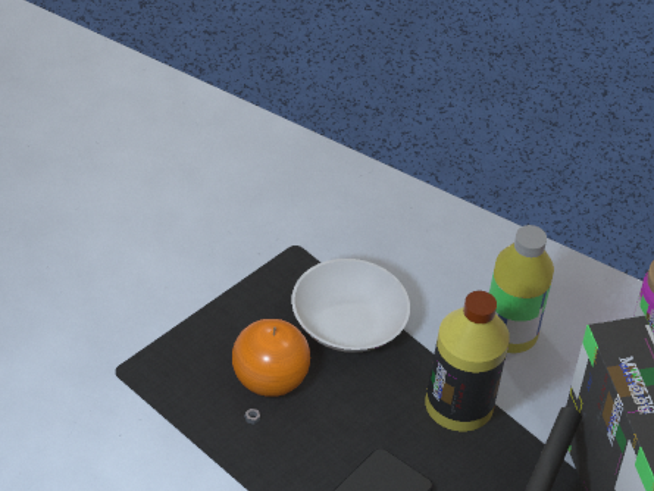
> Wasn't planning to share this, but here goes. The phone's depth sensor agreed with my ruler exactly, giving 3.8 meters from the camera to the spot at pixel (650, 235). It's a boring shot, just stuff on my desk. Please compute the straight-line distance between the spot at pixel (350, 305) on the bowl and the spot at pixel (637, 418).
0.38 meters
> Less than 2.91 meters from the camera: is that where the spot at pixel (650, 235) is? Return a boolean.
False
